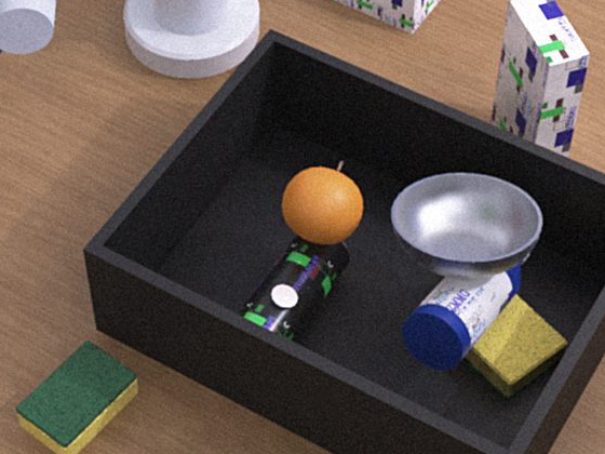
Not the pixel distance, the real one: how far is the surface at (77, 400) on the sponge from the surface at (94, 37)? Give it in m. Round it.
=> 0.5 metres
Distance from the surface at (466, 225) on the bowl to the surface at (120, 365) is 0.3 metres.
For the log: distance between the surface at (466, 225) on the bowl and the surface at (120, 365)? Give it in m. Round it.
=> 0.3 metres
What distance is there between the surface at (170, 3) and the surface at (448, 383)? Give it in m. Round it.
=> 0.4 metres
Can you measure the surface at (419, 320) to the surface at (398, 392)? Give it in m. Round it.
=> 0.1 metres
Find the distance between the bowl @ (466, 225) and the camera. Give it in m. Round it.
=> 1.3 metres
